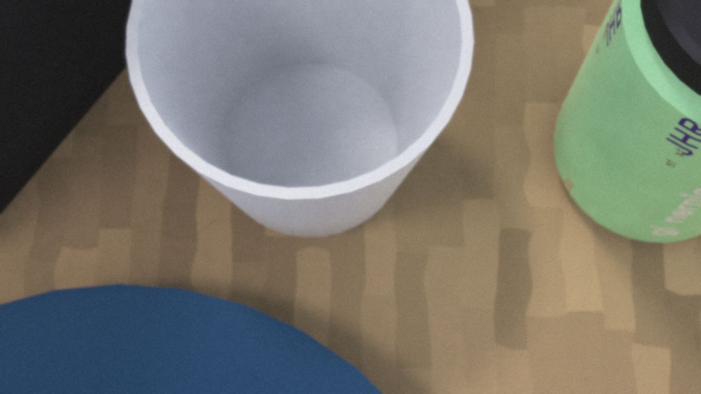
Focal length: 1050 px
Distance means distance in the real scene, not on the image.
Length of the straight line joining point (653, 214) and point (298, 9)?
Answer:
About 0.126m apart.
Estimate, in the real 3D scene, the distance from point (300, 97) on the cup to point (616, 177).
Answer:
Close to 0.111m.
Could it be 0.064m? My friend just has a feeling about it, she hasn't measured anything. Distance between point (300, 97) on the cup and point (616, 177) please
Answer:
It's about 0.111m.
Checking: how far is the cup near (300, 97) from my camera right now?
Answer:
0.356m, roughly.
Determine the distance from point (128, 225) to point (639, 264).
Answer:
Close to 0.168m.
